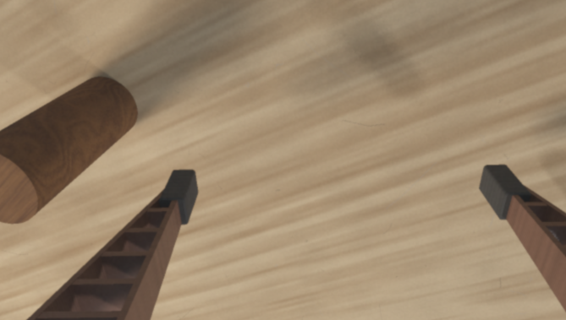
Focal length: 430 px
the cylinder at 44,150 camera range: 137 millimetres.
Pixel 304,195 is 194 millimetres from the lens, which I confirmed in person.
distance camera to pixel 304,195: 194 millimetres.
